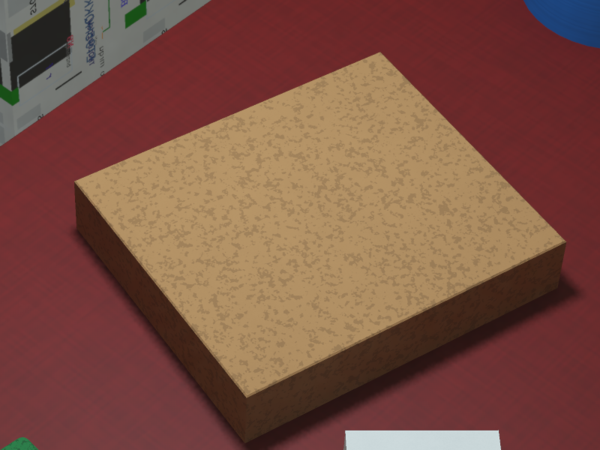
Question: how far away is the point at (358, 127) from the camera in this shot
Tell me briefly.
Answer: The depth is 115.9 cm.

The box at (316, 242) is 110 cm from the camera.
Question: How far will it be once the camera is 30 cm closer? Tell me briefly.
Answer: That comes to 80 cm.

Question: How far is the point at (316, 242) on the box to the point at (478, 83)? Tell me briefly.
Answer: Straight line: 19.5 cm.

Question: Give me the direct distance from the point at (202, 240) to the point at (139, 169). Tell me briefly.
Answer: It comes to 6.1 cm.

